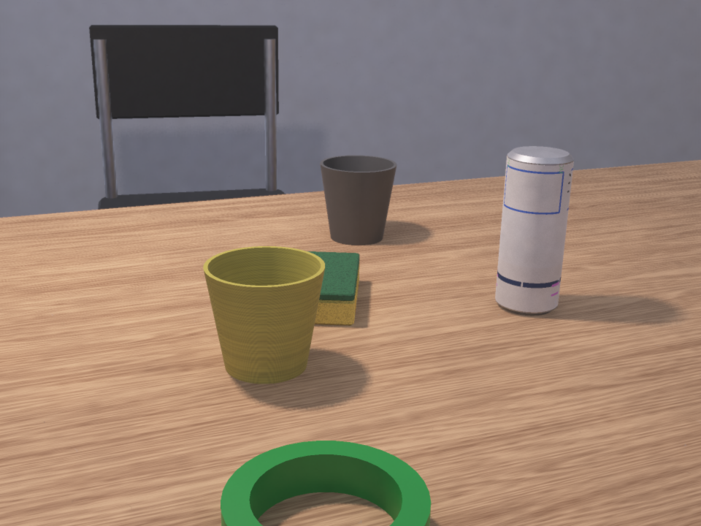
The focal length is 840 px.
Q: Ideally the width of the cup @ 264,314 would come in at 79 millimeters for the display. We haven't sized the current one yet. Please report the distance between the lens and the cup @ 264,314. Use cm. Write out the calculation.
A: Physical size ≈ 6.9 cm
Opposite edges: (213, 315), (315, 315)
Size in pixels = 315 − 213 = 102 px
Distance from the camera = focal length × physical size ÷ size in pixels = 840 × 6.9 ÷ 102 = 56.8 cm
